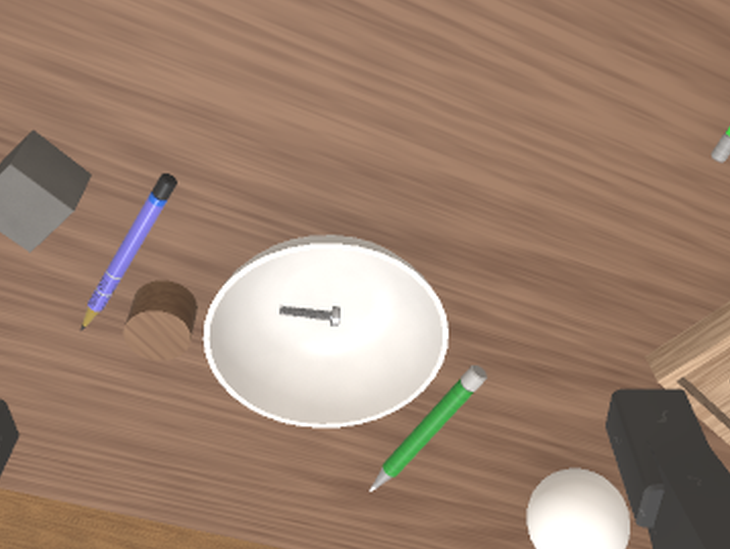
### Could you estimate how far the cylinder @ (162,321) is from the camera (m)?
0.425 m.

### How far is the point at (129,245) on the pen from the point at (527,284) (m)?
0.22 m.

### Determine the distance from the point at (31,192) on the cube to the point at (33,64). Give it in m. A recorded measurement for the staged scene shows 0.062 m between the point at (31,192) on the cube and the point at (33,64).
0.062 m.

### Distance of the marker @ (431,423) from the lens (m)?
0.527 m.

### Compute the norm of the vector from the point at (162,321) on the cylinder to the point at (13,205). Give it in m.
0.102 m.

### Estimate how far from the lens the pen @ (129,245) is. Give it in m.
0.434 m.

